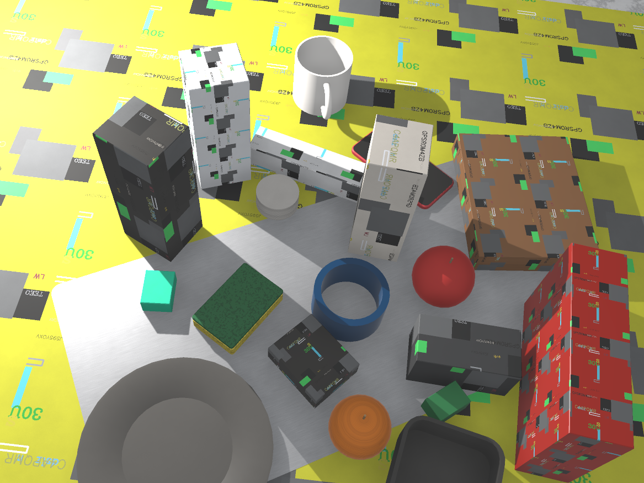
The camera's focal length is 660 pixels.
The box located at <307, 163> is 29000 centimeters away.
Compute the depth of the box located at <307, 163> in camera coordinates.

About 91.6 centimeters, going by the photo. Is 29000 centimeters a typo?

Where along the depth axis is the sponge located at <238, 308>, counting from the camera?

80.7 centimeters

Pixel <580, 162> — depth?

100.8 centimeters

